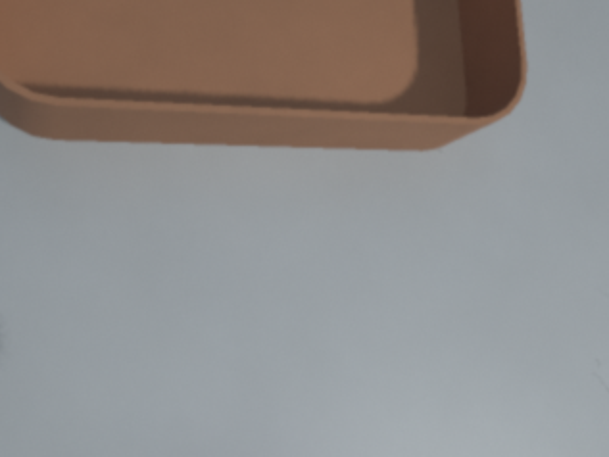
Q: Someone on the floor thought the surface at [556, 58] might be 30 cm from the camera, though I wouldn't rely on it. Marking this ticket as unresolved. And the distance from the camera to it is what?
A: The surface at [556, 58] has a depth from the camera of 37.3 cm.
